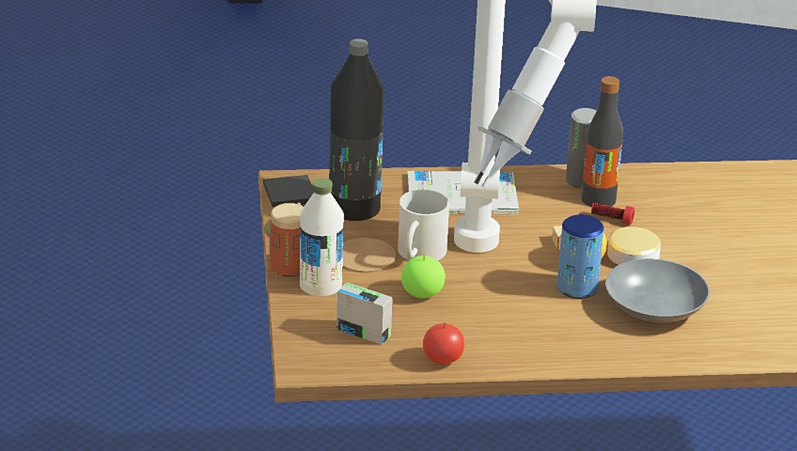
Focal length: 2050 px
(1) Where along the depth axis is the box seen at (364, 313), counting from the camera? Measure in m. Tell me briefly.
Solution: Close to 3.12 m.
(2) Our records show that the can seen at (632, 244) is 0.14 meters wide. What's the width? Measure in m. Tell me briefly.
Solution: 0.14 m
